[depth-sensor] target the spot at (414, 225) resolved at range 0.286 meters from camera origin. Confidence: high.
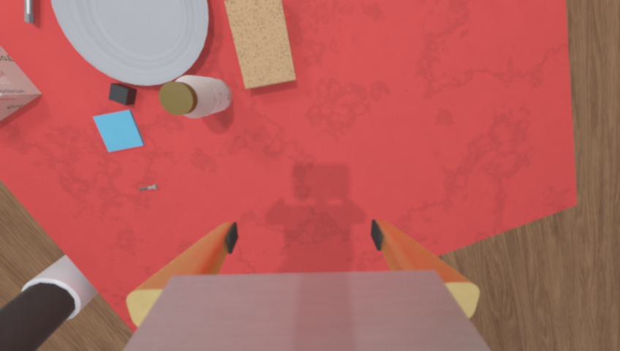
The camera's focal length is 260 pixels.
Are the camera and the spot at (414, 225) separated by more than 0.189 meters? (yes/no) Yes
